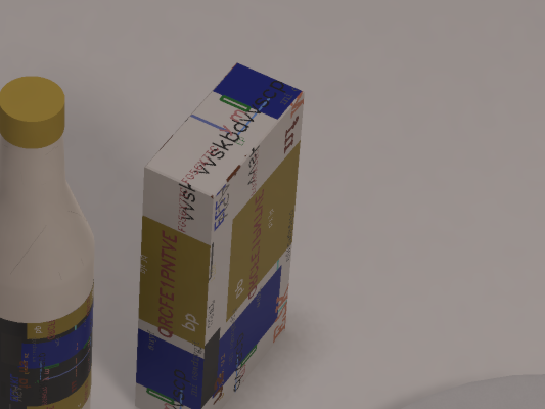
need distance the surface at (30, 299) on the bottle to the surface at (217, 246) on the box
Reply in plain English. I get 0.1 m.
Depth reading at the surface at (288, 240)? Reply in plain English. I'd estimate 1.81 m.
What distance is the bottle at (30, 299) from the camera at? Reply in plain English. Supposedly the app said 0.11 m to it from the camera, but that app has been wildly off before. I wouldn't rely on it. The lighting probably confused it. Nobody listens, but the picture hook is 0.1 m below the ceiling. The camera is 1.69 m from the bottle at (30, 299).
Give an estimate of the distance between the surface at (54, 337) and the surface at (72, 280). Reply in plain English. ~0.04 m
